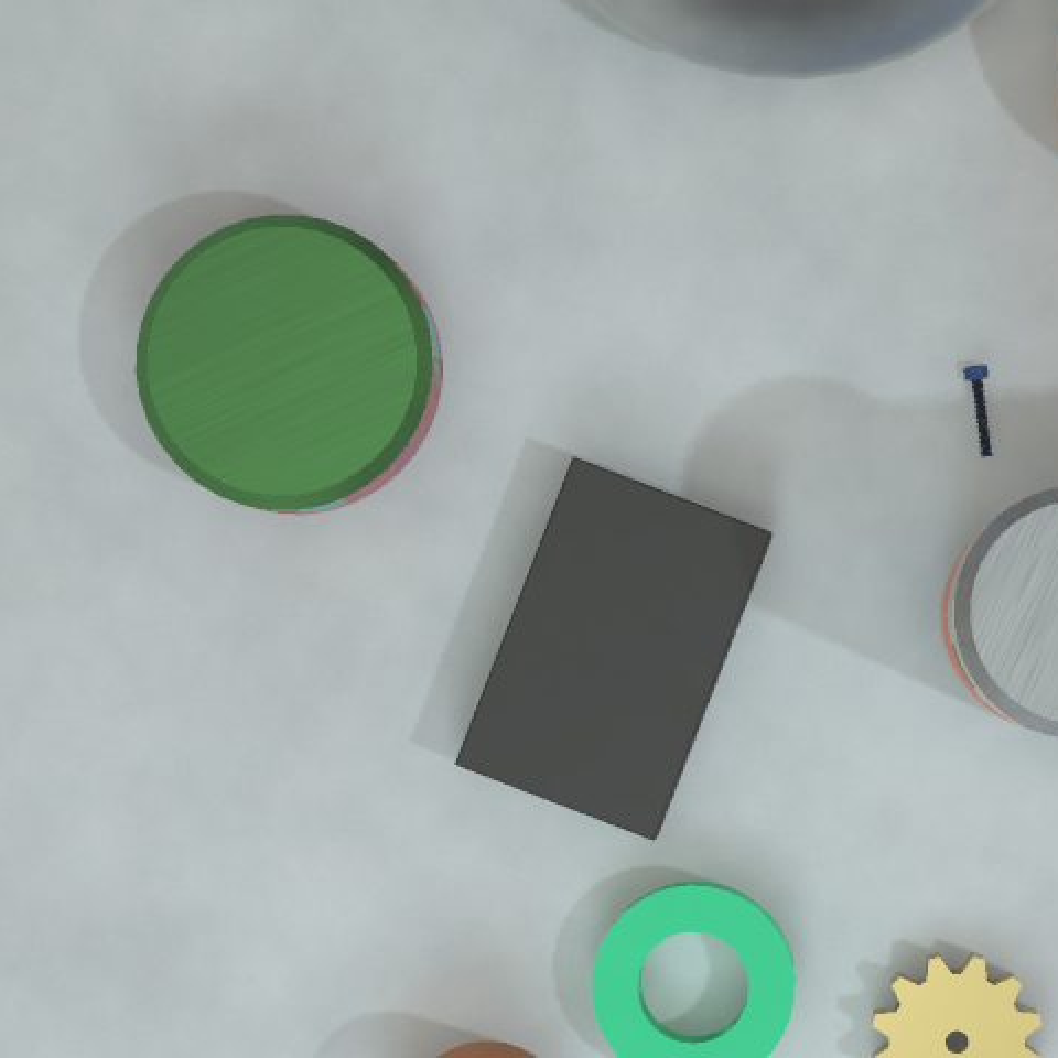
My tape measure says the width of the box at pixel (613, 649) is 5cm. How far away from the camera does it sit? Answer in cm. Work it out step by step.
True size = 5.0 cm (your figure)
Opposite edges: (515, 611), (715, 687)
Size in pixels = √((715 − 515)² + (687 − 611)²) = 214 px
Focal length ≈ 3410 px
Depth = focal length × true size ÷ size in pixels = 3410 × 5.0 ÷ 214 = 79.7 cm
